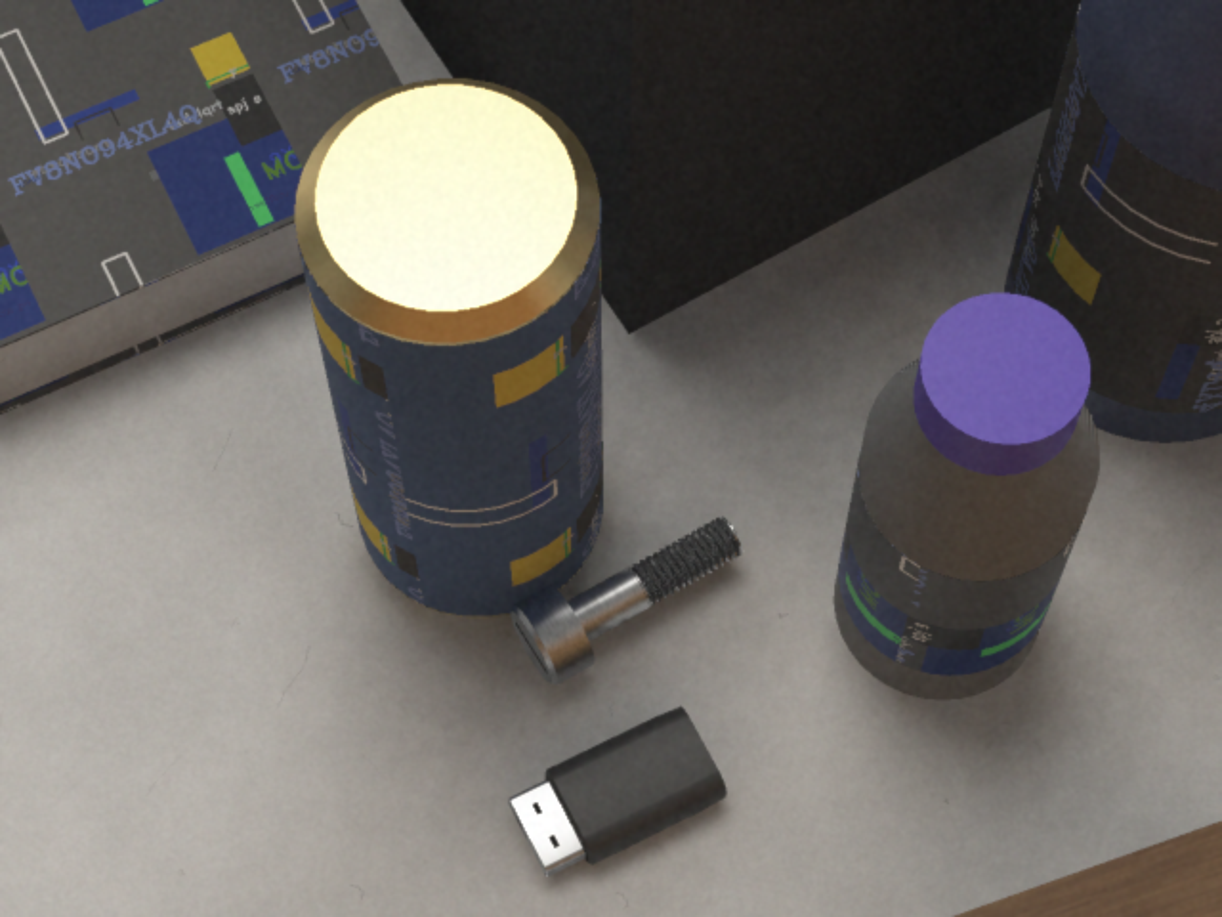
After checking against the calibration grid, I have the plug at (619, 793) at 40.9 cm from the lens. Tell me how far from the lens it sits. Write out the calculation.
Depth ≈ 40.9 cm (given)
There's nothing to calculate: the depth is 40.9 cm.
